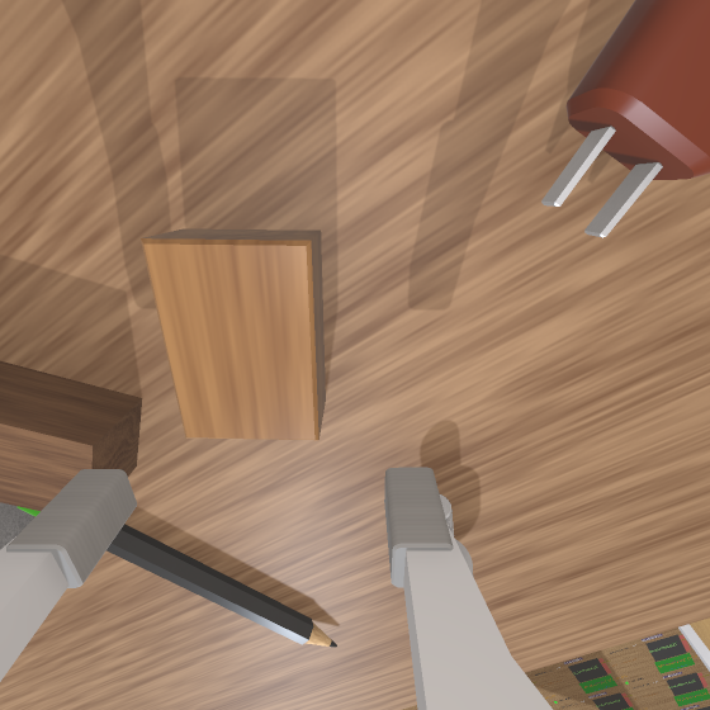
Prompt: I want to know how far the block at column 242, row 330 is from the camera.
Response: Estimated at 3.2 in.

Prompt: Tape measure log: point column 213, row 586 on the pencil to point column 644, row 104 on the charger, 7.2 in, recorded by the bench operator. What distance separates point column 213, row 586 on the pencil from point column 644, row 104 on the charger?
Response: No need to estimate: it's 7.2 in.

